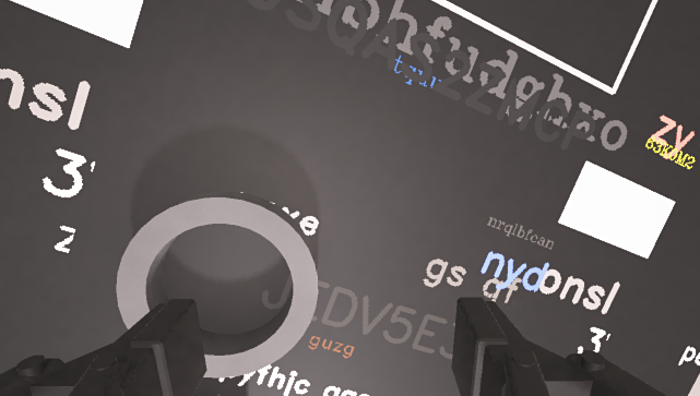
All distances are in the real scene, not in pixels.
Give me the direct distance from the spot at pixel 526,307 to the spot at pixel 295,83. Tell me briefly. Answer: ~21.6 cm
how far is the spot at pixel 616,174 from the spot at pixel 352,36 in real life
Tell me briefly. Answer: Straight line: 20.1 cm.
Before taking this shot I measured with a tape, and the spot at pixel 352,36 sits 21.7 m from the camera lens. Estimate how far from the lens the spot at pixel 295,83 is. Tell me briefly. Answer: The depth is 21.7 cm.
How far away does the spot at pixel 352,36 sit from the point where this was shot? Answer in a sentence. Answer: I think there's been a mix-up: it looks like 21.7 cm, not 21.7 m.
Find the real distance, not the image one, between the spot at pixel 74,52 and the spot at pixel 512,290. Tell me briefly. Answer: I'd say 29.5 cm.
